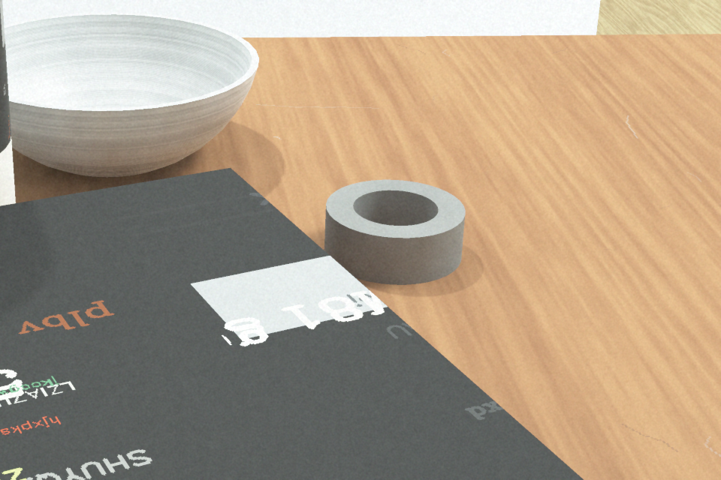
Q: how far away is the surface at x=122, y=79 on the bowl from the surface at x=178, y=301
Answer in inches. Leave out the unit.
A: 9.7
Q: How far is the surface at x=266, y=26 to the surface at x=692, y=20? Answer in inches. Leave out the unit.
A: 58.5
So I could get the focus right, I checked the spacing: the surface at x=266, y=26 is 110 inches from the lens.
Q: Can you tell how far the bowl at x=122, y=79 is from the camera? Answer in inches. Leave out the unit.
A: 24.9
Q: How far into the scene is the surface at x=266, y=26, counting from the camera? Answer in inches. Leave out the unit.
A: 110
